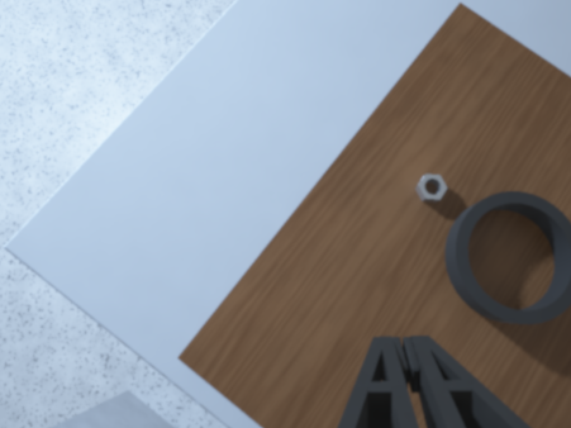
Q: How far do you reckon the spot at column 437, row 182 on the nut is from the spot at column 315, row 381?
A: about 17 cm
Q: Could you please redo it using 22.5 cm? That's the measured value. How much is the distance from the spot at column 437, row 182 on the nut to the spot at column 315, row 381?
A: 22.5 cm
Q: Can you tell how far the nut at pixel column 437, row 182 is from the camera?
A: about 45.4 cm
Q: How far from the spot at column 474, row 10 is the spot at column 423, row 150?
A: about 18.7 cm
